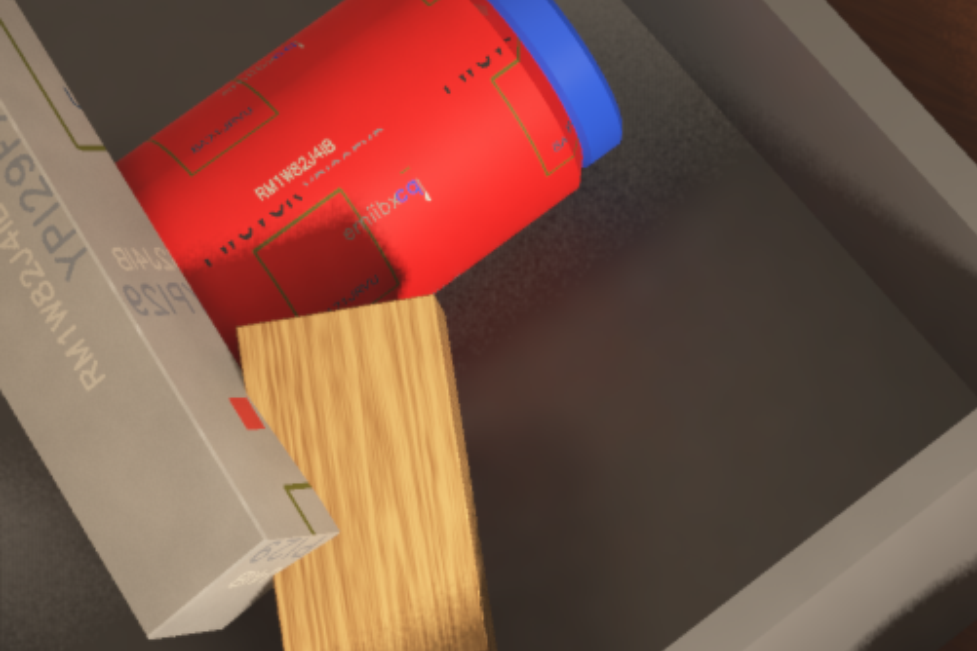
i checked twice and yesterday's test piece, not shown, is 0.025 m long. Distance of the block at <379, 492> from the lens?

1.29 m.

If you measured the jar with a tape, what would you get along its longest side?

0.13 m.

